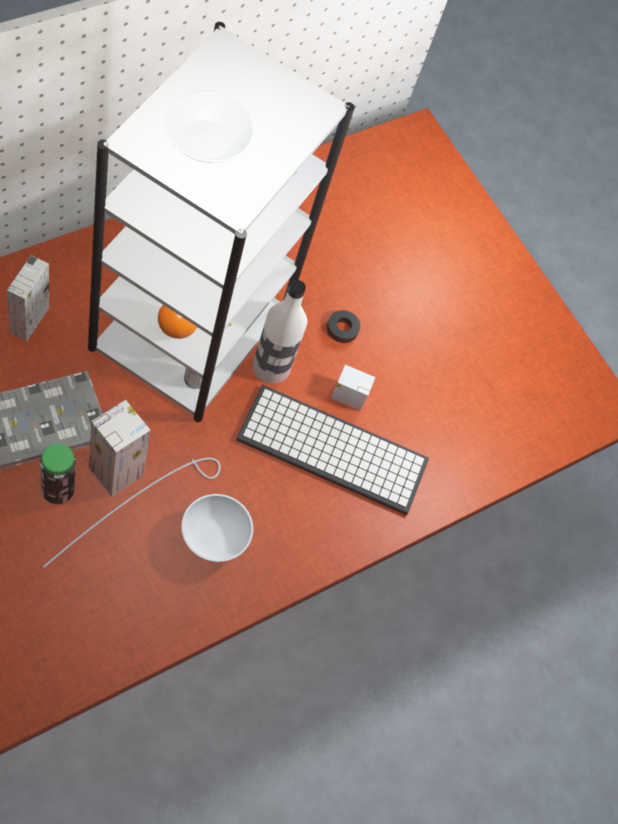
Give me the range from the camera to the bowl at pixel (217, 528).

2.26 meters

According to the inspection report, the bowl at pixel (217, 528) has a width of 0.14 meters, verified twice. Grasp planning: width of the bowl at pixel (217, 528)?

0.14 meters

